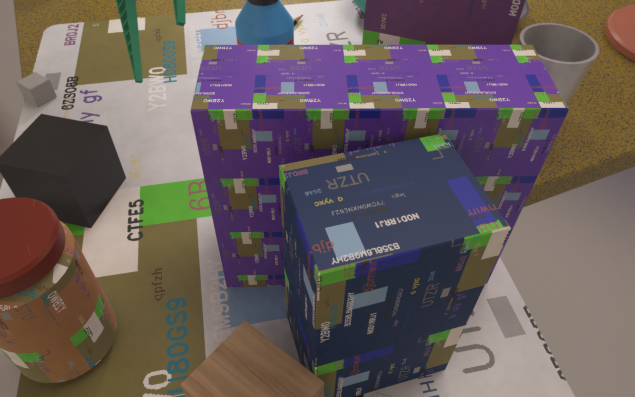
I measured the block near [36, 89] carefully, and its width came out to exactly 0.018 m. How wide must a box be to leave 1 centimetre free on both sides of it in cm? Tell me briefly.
Going by the figure you gave, it's 3.8 centimetres.

